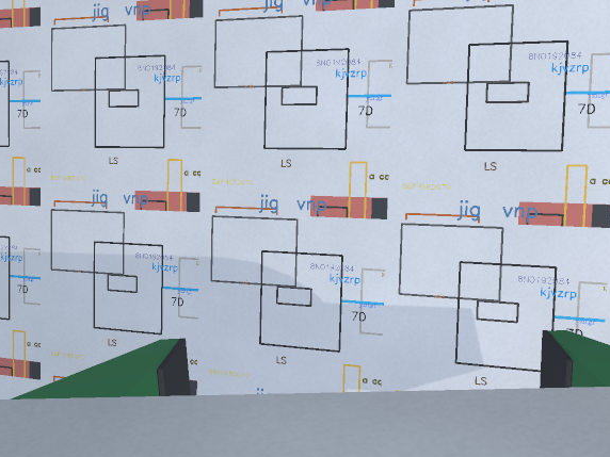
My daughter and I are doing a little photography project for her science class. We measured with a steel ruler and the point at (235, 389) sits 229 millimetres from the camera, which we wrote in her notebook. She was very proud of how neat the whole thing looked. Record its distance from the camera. It's 229 millimetres.
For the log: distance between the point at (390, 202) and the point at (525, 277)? I get 51 millimetres.
